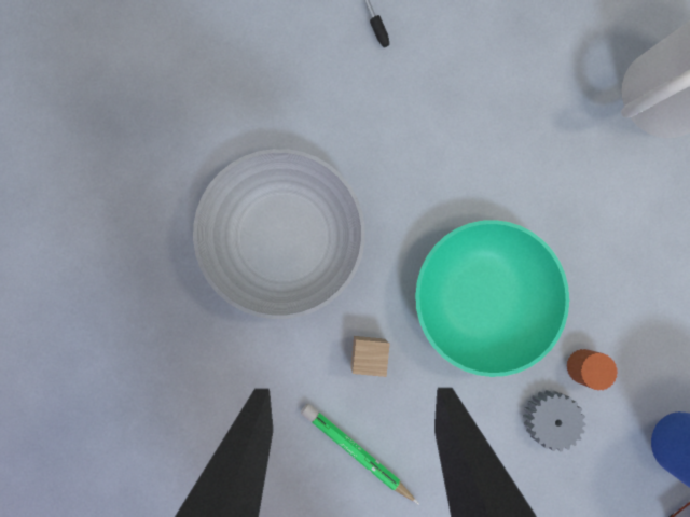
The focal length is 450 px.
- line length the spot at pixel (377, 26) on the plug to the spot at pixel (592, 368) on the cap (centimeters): 32
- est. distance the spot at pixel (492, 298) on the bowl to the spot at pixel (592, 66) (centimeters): 21.7
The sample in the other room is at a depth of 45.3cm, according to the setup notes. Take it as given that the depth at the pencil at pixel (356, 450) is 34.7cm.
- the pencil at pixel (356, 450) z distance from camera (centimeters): 34.7
